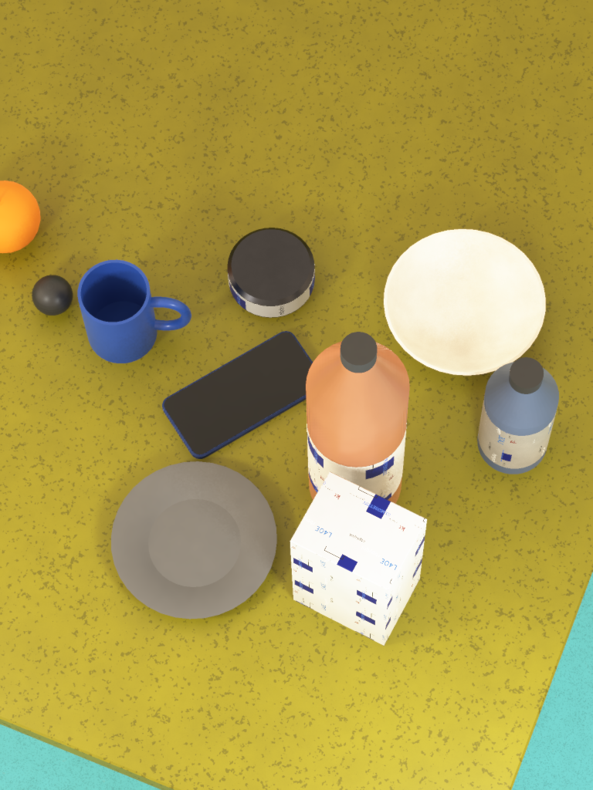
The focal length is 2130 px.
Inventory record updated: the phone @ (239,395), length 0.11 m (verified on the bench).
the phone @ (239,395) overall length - 0.11 m
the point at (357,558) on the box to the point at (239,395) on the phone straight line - 0.22 m
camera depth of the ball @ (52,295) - 1.54 m
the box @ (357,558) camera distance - 1.35 m
